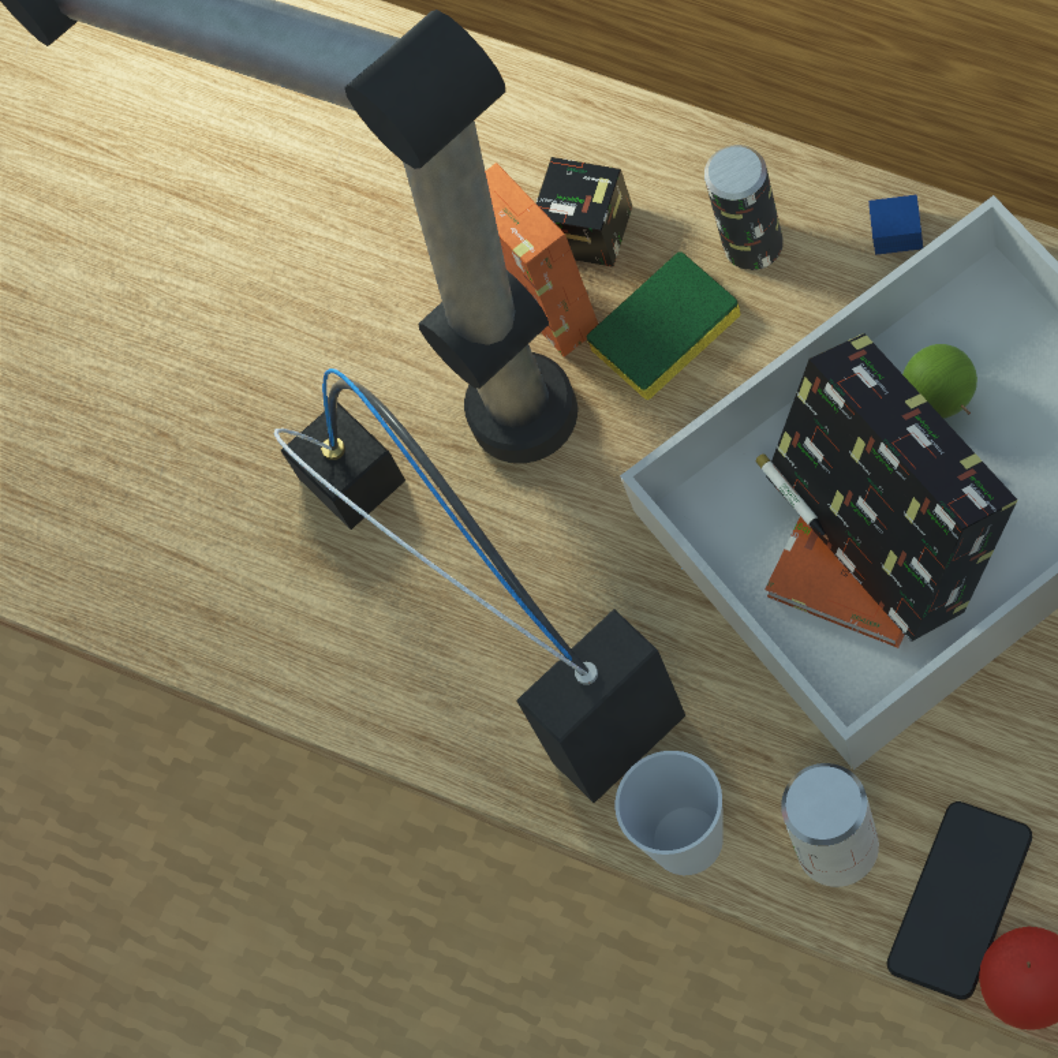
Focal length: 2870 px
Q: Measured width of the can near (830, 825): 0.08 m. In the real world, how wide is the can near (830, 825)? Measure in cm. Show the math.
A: True size = 8.0 cm (given)
Answer: 8.0 cm
